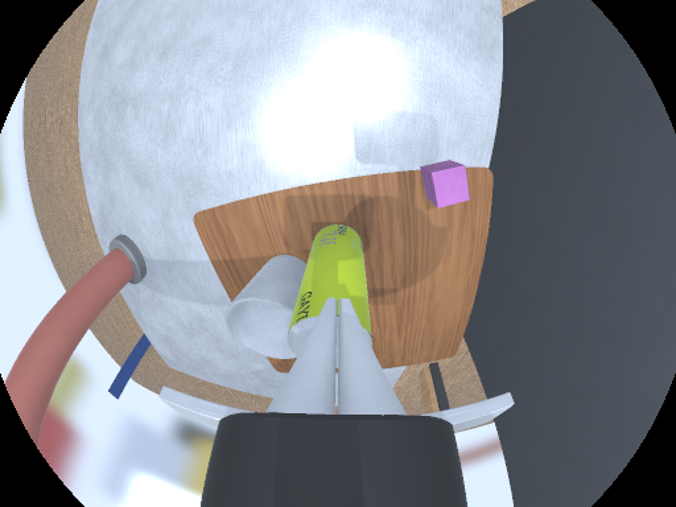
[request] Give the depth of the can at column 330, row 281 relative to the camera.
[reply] 14.4 centimetres.
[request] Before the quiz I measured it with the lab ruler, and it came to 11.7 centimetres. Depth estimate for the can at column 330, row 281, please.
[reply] No need to estimate: it's 11.7 centimetres.
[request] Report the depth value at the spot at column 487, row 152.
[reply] The camera is 14.6 centimetres from the spot at column 487, row 152.
